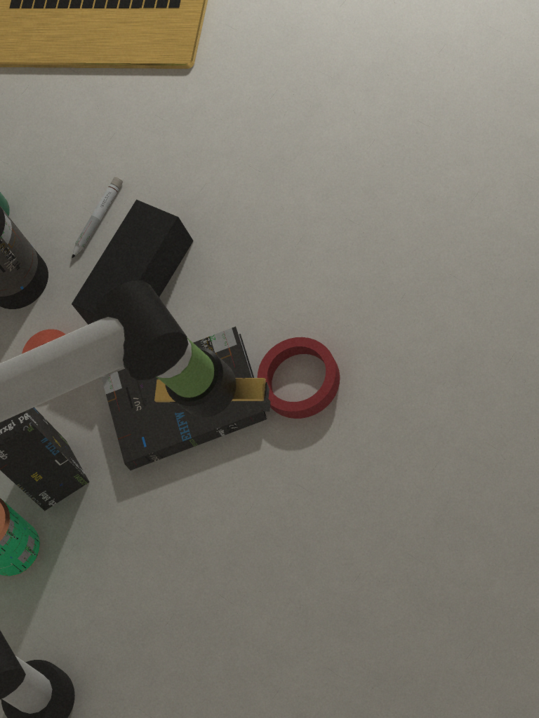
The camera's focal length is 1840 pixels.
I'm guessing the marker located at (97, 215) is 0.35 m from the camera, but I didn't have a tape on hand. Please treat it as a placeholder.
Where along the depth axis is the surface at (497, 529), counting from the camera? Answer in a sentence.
The depth is 2.18 m.
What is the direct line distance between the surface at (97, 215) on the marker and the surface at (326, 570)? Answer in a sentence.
I'd say 0.61 m.
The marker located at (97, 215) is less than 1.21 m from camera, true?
No.
